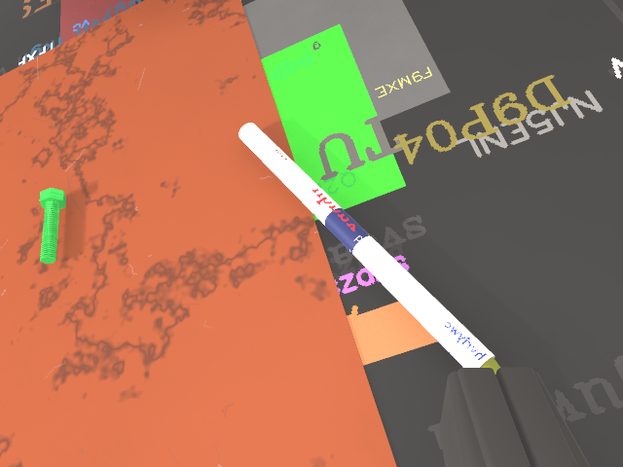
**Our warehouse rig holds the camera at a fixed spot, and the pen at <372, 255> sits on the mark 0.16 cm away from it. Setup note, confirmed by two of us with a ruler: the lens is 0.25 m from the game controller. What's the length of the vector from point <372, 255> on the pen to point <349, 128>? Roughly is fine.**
roughly 0.06 m

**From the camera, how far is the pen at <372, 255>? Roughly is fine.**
That 0.16 cm doesn't fit this picture. I'd estimate 0.16 m.

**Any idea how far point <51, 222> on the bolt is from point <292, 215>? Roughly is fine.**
roughly 0.11 m

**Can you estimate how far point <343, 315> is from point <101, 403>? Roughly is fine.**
roughly 0.09 m

